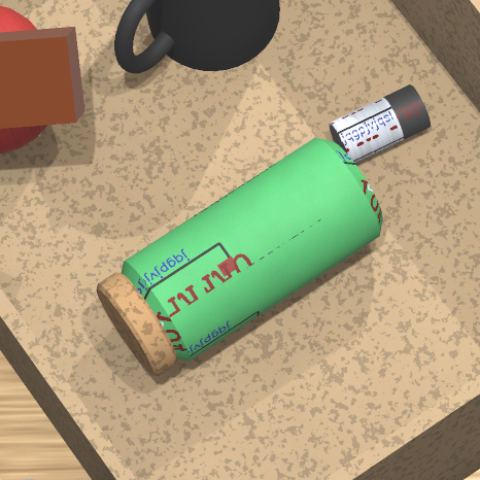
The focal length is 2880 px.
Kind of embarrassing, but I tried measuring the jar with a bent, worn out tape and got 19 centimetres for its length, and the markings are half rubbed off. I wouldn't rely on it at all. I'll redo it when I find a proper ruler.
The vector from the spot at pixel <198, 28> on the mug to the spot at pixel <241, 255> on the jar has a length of 14 centimetres.
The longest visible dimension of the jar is 15 centimetres.
